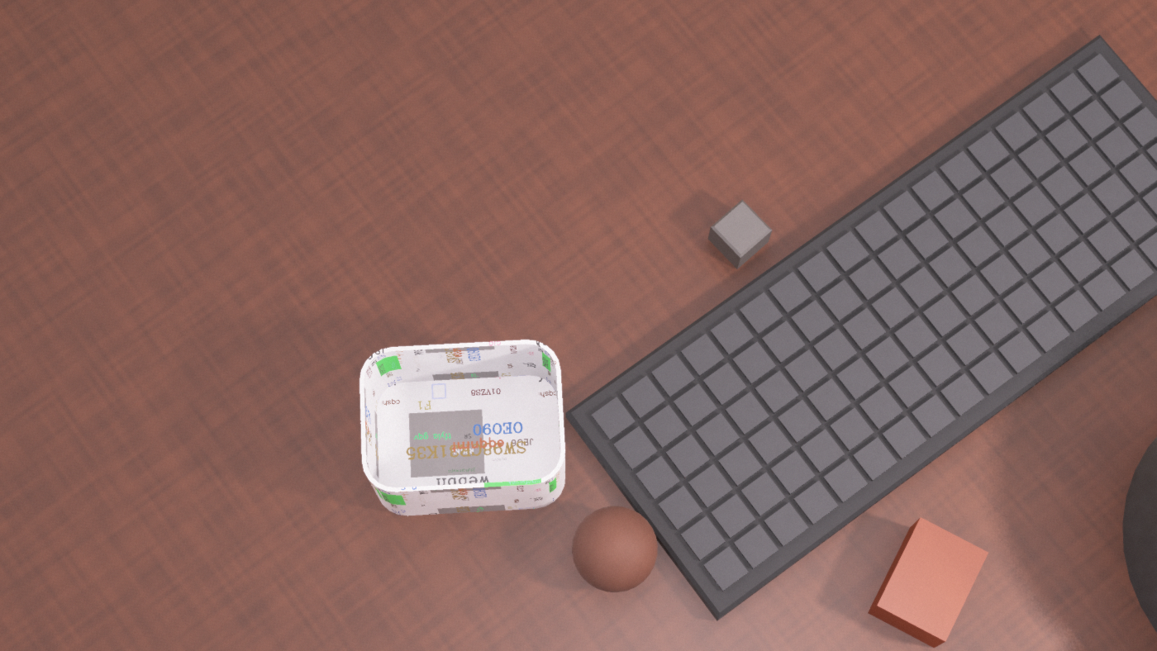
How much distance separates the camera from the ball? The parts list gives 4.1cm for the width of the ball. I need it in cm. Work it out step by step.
True size ≈ 4.1 cm (given)
Edge pixels: (572, 548), (657, 548)
Size in the image = 657 - 572 = 85 px
Focal length ≈ 1910 px
Distance = focal length × true size / size in the image = 1910 × 4.1 / 85 = 92.1 cm
